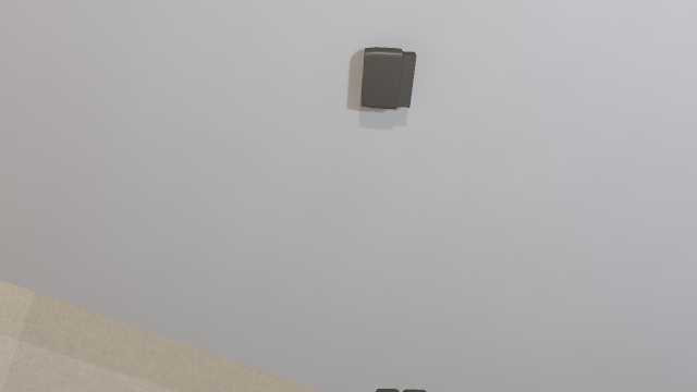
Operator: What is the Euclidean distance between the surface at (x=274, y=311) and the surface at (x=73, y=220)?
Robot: Approximately 14.6 cm
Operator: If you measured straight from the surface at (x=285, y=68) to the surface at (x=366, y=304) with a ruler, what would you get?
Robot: Approximately 17.9 cm
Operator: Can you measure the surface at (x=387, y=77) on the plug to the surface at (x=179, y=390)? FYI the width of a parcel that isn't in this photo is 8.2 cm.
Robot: Approximately 163.2 cm
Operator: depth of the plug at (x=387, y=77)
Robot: Approximately 31.7 cm
